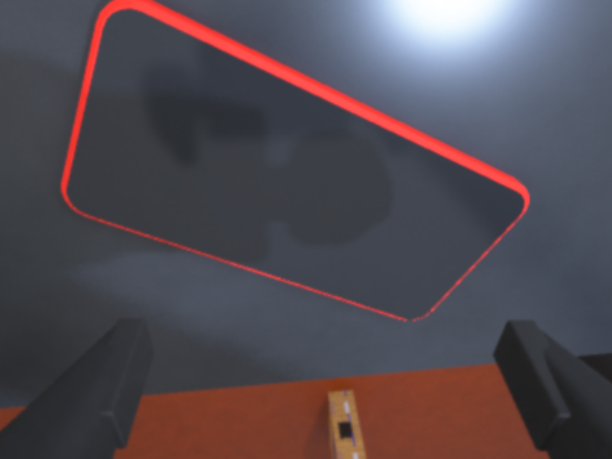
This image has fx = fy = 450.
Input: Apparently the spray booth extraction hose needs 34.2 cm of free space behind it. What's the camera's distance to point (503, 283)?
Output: 20.4 cm
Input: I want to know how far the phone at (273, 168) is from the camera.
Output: 15 cm
